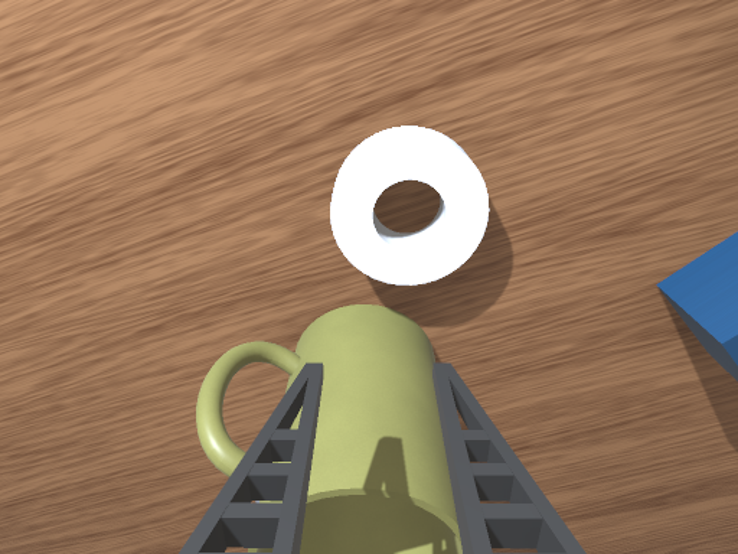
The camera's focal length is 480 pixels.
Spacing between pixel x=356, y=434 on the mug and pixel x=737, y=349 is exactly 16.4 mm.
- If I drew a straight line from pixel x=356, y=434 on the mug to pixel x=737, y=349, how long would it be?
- About 16.4cm, going by the photo. Is 16.4 mm a typo?
